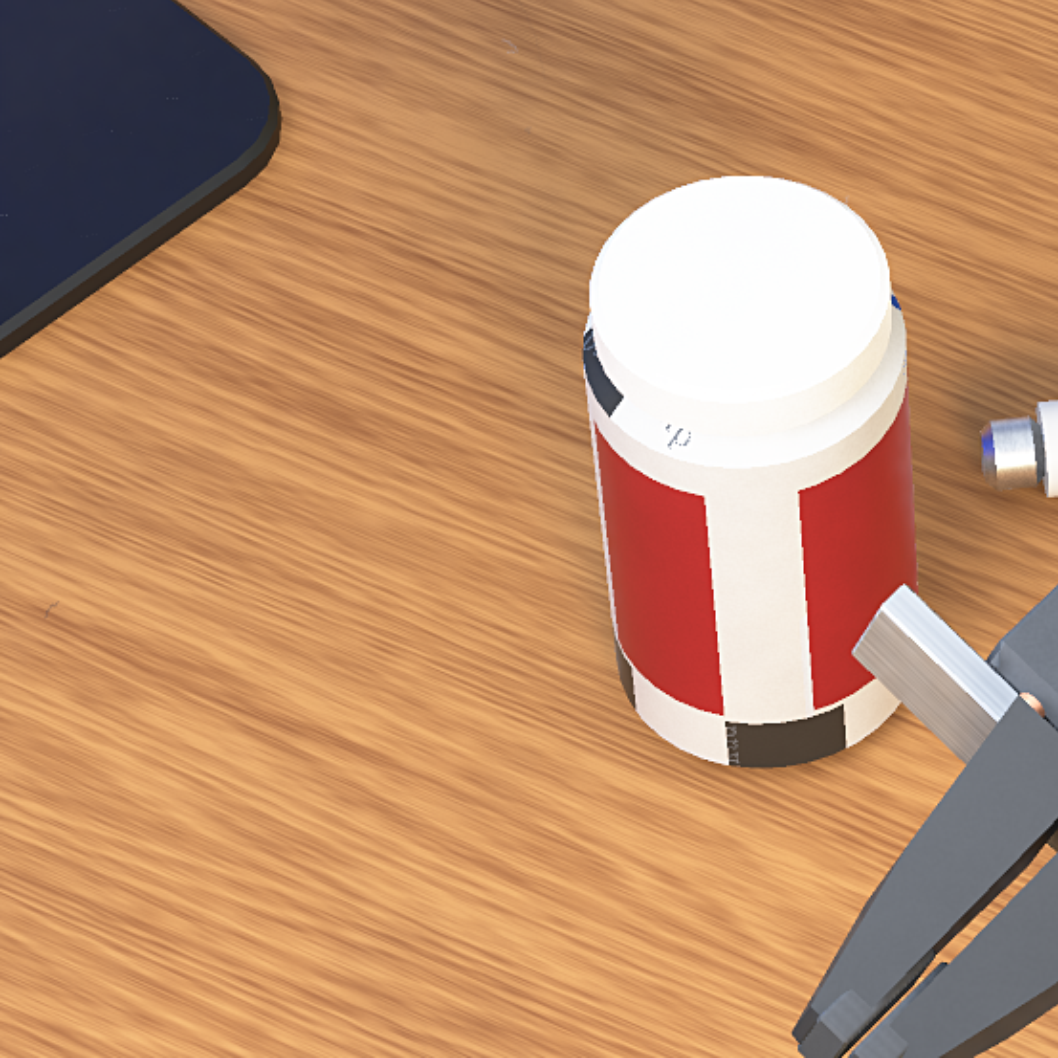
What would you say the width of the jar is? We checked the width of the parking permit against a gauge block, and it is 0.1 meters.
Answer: The jar: about 0.07 meters.
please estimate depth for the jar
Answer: The jar sits about 1.26 meters away.
